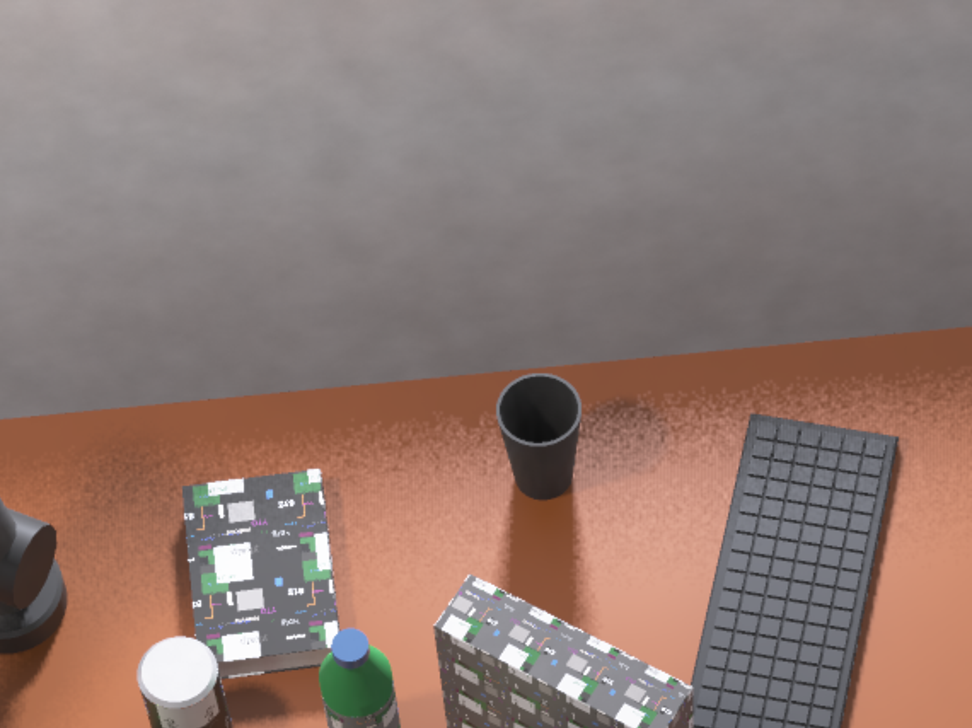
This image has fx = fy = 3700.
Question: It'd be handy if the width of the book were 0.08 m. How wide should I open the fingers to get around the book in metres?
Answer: 0.12 m

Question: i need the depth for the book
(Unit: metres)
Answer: 3.15 m

